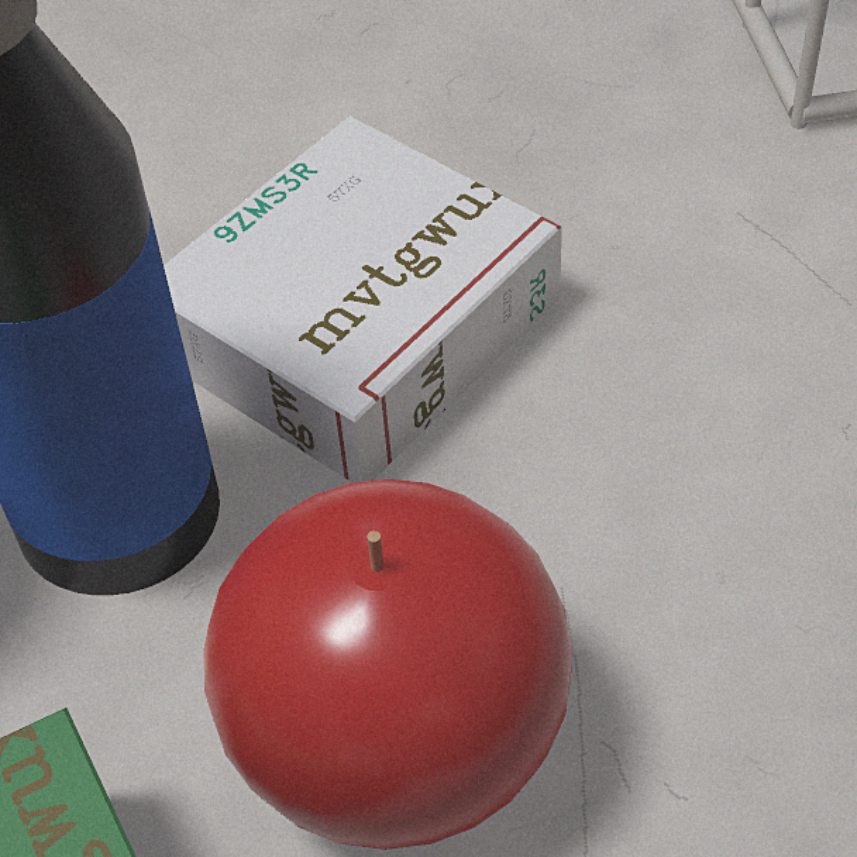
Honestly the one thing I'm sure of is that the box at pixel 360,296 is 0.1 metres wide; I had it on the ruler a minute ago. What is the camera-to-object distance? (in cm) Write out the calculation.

Actual span ≈ 10.0 cm (your figure)
Endpoints: (234, 406), (467, 177)
Span in pixels = √((467 − 234)² + (406 − 177)²) = 327 px
Focal length ≈ 1600 px
Distance = focal length × actual span / span in pixels = 1600 × 10.0 / 327 = 48.9 cm
